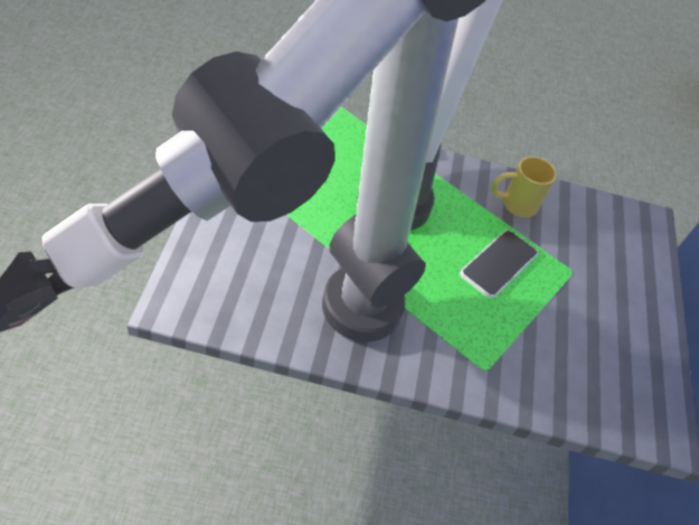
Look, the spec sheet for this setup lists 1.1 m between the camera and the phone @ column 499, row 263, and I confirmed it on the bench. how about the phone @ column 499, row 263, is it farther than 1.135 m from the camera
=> no
